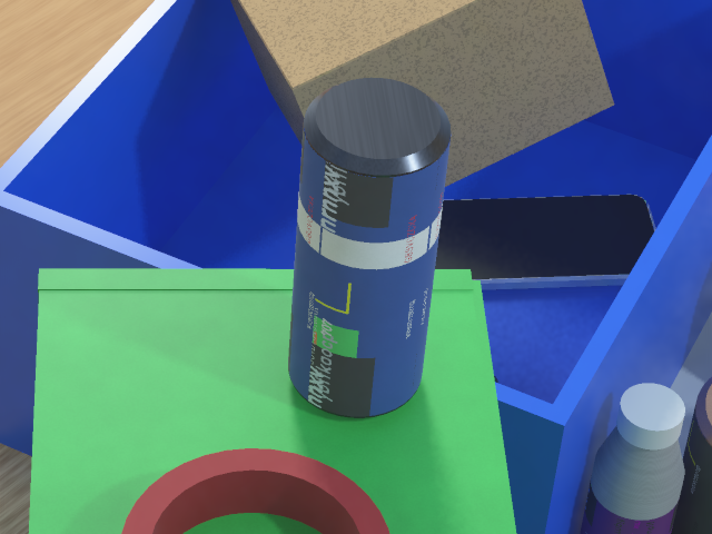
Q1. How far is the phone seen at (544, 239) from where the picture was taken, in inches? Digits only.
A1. 54.1

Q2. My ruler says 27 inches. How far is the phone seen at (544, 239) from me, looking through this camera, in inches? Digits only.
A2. 27

